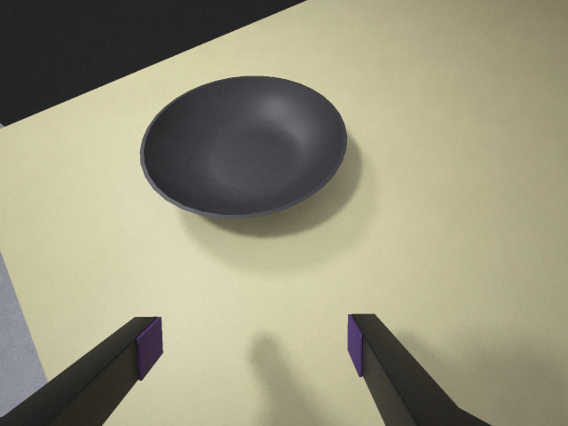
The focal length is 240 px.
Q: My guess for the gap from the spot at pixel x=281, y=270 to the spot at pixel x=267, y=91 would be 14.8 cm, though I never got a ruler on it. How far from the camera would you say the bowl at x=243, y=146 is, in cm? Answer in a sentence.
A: The z-distance from the camera to the bowl at x=243, y=146 is 23.5 centimetres.
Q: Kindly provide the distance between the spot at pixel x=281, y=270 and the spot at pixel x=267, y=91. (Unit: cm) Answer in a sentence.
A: As the crow flies, the spot at pixel x=281, y=270 to the spot at pixel x=267, y=91 is 18.5 centimetres.
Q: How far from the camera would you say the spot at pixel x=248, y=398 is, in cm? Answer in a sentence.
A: The depth of the spot at pixel x=248, y=398 is 13.5 centimetres.
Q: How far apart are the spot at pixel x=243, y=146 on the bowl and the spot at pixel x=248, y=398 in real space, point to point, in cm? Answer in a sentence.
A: The straight-line distance between the spot at pixel x=243, y=146 on the bowl and the spot at pixel x=248, y=398 is 20.1 centimetres.
